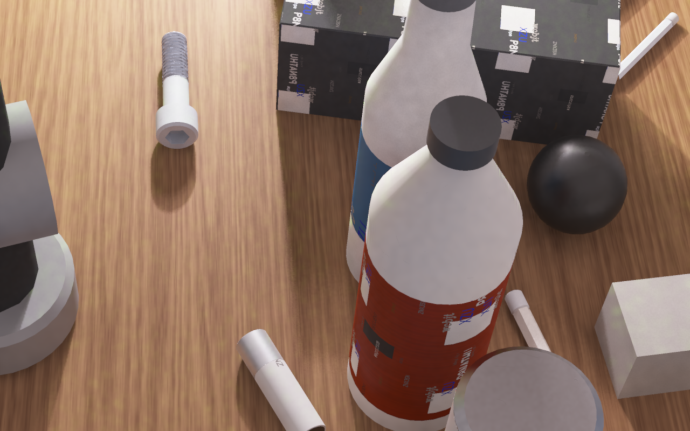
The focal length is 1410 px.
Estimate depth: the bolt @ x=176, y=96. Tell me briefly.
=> 32.9 inches, roughly.
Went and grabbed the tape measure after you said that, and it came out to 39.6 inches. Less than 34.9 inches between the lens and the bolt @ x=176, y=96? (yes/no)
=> no
